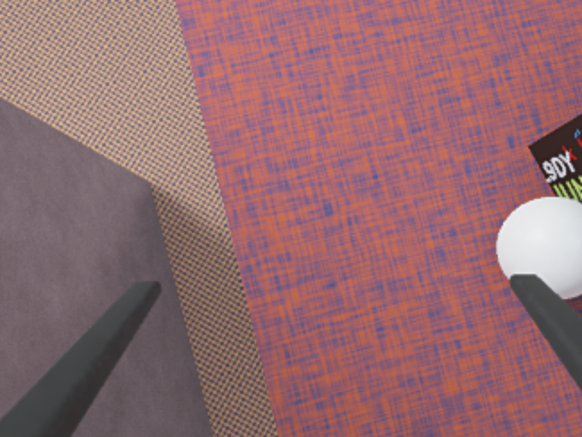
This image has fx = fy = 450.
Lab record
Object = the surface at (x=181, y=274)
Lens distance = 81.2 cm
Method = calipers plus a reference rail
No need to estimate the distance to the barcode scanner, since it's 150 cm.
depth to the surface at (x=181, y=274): 81.2 cm
